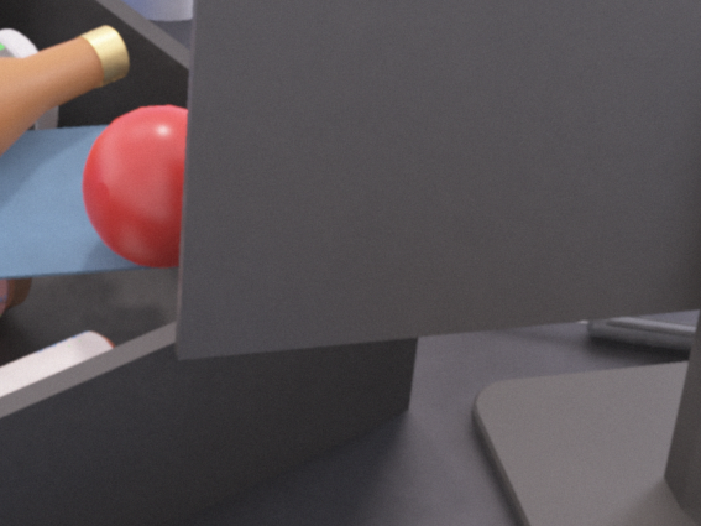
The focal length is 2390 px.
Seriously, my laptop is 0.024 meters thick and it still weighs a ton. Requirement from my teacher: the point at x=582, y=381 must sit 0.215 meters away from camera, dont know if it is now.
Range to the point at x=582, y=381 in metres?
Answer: 1.315
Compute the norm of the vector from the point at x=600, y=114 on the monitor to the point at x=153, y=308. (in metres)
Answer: 0.342
